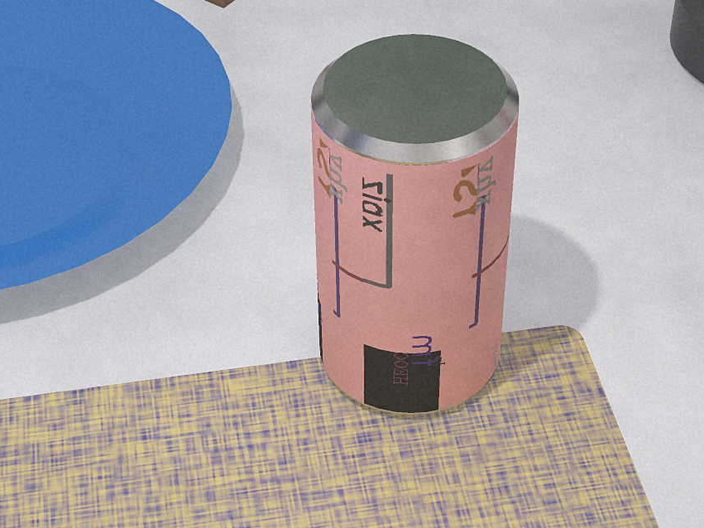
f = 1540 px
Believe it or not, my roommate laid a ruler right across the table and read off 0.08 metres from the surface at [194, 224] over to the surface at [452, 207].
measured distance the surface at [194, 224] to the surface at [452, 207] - 0.08 metres
